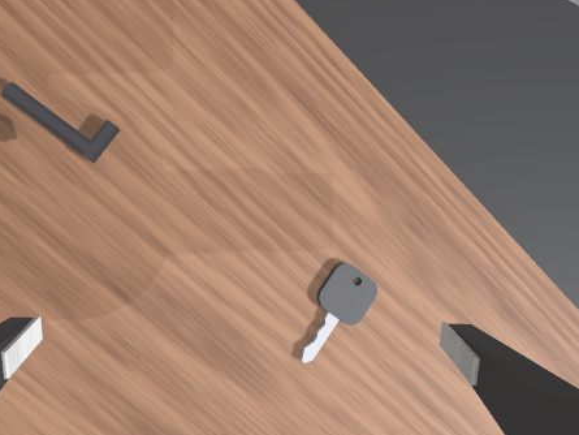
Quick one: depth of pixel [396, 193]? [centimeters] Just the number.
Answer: 24.2
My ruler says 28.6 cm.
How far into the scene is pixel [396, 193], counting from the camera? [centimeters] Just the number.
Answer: 28.6
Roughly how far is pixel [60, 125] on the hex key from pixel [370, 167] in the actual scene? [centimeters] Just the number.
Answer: 15.9
